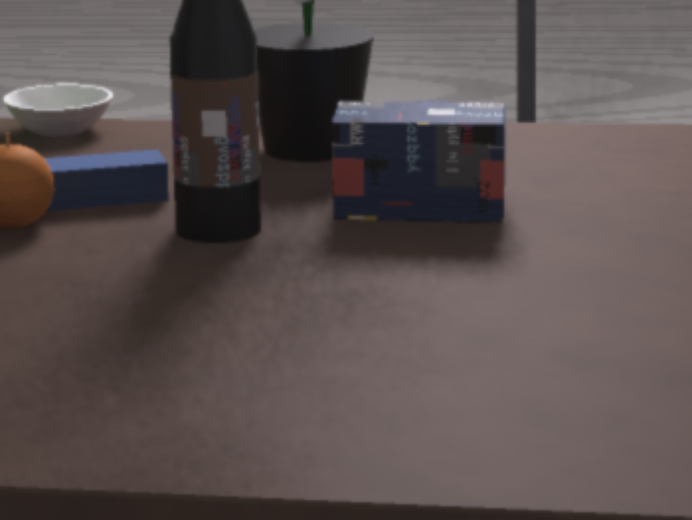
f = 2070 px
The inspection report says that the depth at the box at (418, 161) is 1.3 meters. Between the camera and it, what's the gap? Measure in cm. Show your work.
Depth = 130.0 cm (as stated)
Answer: 130.0 cm
